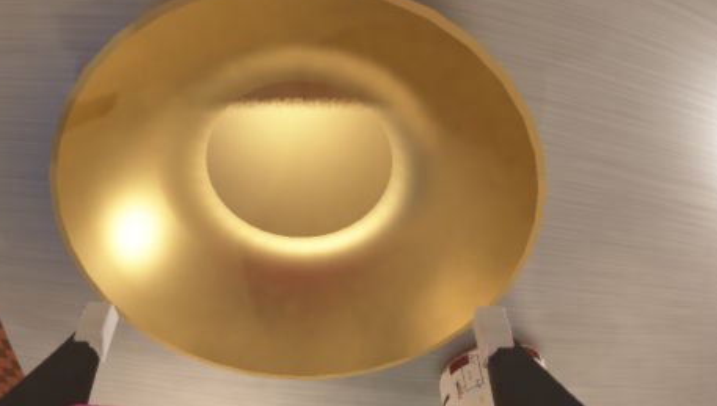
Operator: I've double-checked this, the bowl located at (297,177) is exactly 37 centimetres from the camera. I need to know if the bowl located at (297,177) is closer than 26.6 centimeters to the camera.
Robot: no
